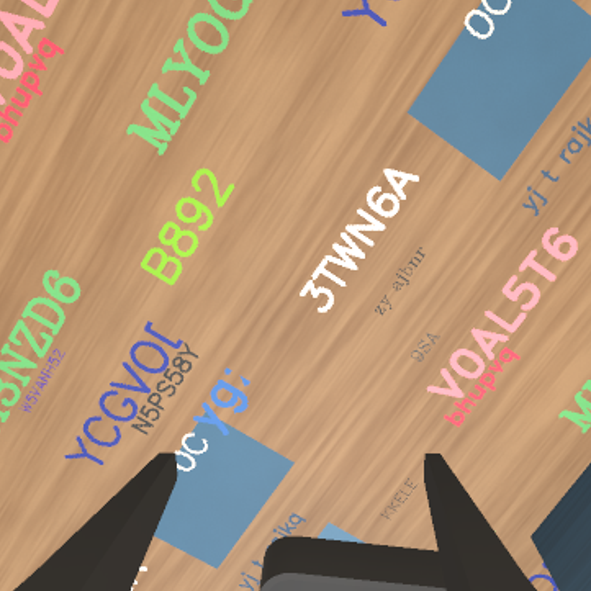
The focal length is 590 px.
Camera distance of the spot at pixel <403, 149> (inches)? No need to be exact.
9 in
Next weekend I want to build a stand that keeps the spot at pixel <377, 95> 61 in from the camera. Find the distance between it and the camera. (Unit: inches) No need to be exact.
9 in
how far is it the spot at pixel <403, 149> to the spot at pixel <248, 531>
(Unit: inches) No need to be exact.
7 in
